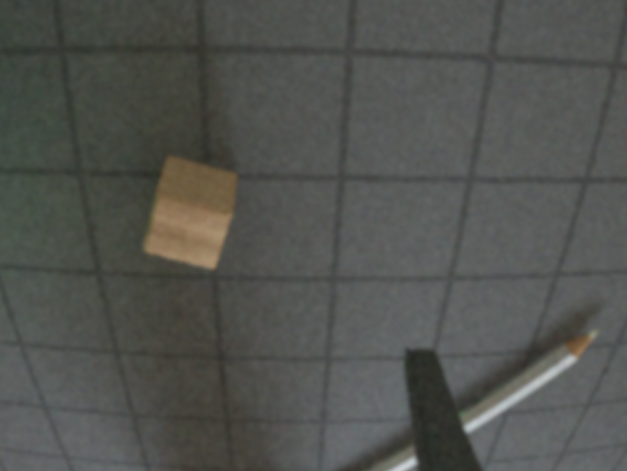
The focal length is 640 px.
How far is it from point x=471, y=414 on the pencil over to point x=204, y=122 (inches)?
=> 5.9 inches
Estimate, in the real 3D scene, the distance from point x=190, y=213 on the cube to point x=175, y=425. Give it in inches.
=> 4.8 inches
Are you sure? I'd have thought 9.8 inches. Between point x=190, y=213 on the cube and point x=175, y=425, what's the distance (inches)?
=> 4.8 inches
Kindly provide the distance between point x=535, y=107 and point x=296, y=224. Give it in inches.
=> 3 inches
